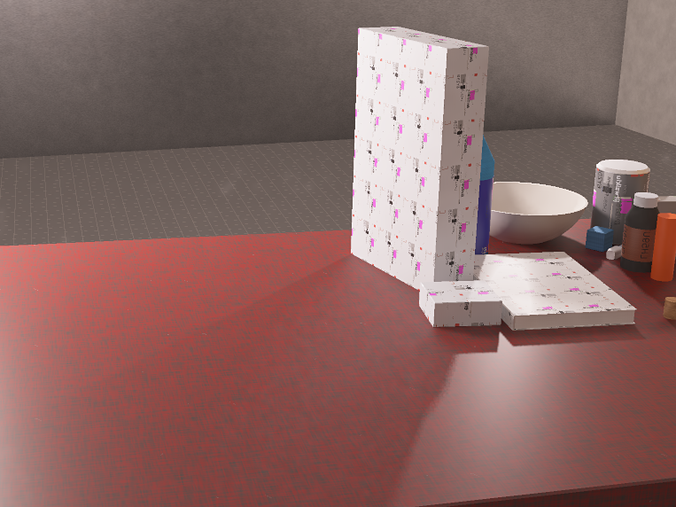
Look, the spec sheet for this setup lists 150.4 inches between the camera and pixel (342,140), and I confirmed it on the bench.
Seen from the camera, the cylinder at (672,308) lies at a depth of 38.3 inches.
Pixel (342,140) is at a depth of 150.4 inches.
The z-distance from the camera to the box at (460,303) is 37 inches.
